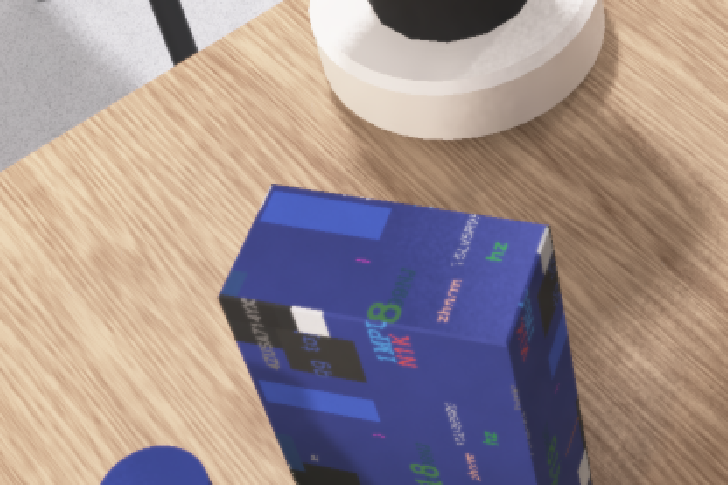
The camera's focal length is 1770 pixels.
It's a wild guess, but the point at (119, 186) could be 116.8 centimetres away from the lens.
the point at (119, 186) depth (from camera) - 75.7 centimetres
